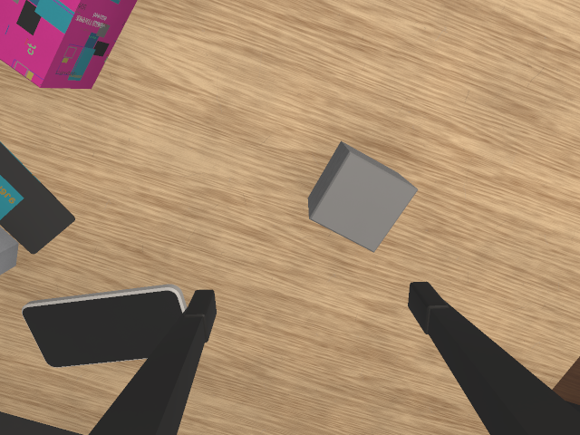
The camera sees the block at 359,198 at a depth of 200 millimeters.
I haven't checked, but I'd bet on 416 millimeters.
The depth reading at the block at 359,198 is 200 millimeters.
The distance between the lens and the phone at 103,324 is 285 millimeters.
